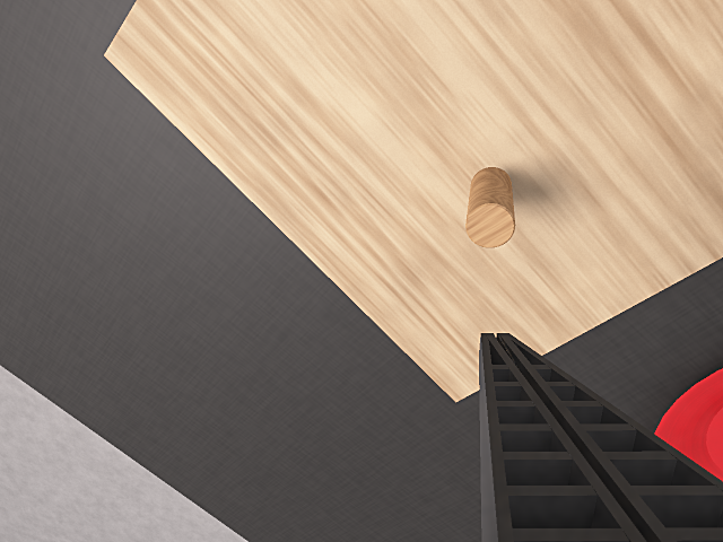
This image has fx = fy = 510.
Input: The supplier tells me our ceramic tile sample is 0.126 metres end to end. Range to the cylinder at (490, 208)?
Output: 0.256 metres
